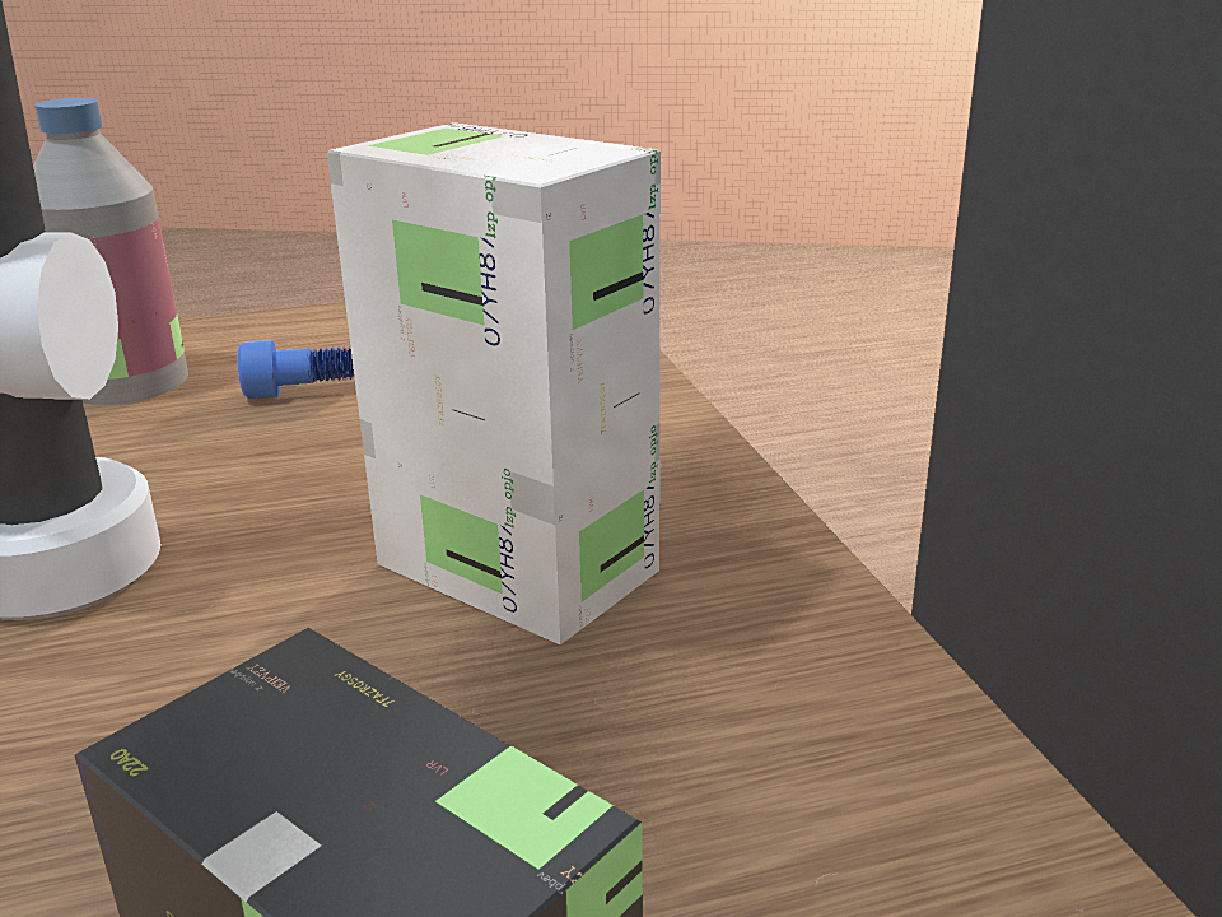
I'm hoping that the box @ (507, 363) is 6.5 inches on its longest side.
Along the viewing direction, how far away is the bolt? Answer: About 24.8 inches
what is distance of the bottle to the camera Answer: About 23.8 inches
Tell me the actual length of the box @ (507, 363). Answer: About 7.2 inches
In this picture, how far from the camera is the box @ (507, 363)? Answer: About 15.3 inches
